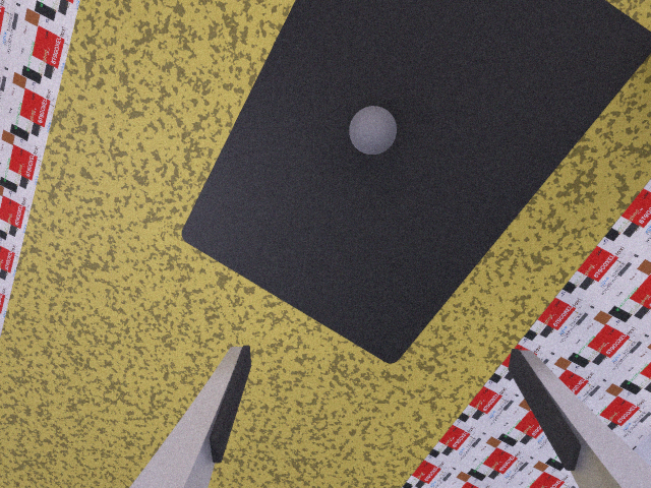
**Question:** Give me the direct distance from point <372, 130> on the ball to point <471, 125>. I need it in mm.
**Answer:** About 92 mm

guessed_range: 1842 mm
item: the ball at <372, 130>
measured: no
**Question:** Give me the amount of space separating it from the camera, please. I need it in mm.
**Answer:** About 347 mm

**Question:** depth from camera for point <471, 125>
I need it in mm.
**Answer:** About 373 mm

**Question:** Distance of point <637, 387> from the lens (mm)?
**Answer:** About 1243 mm

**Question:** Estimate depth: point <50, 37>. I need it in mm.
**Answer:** About 1140 mm

